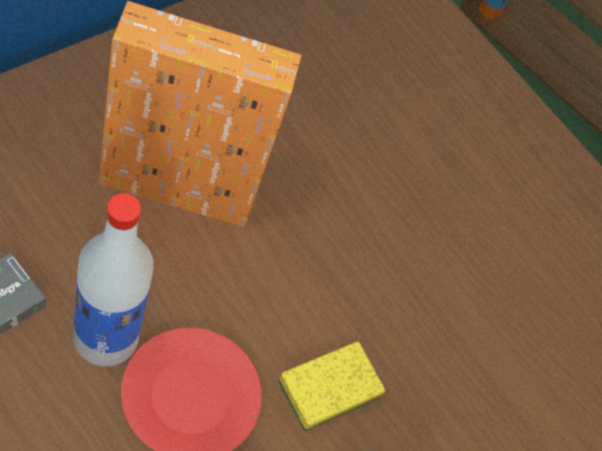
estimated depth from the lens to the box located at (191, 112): 44.7 inches
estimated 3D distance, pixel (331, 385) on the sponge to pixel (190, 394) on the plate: 6.5 inches
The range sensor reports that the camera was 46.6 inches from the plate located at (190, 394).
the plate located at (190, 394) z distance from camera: 46.6 inches
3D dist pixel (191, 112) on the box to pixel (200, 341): 10.8 inches
